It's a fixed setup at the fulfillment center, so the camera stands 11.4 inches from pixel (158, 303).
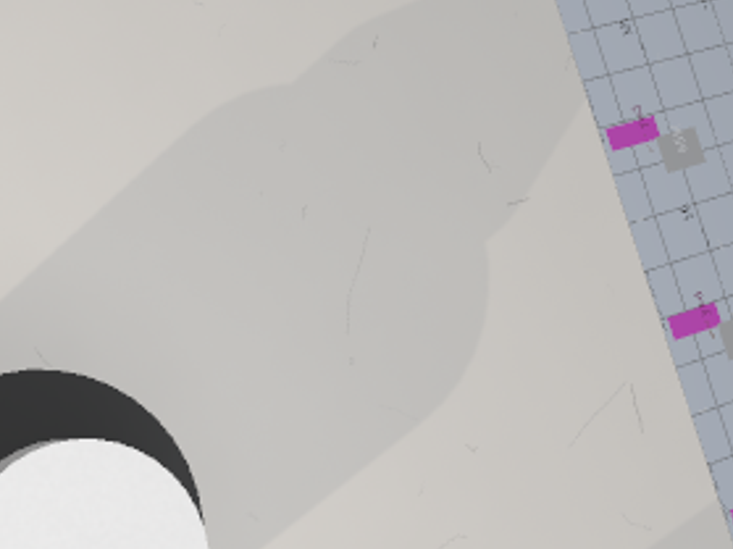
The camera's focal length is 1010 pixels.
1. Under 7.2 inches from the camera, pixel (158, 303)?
No
